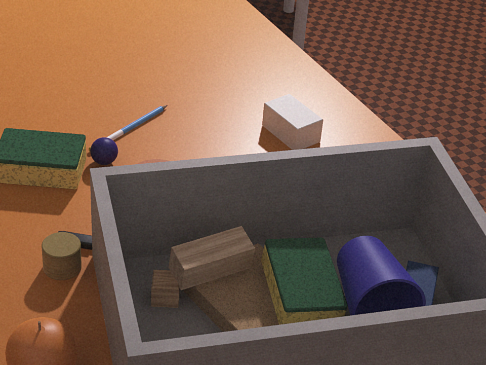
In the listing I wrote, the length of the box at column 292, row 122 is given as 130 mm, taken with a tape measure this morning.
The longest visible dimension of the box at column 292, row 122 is 130 mm.
